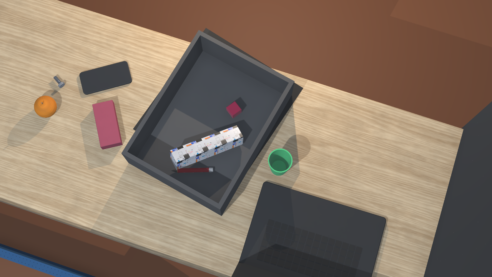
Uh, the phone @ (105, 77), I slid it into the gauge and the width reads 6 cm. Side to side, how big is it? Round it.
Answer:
6 cm
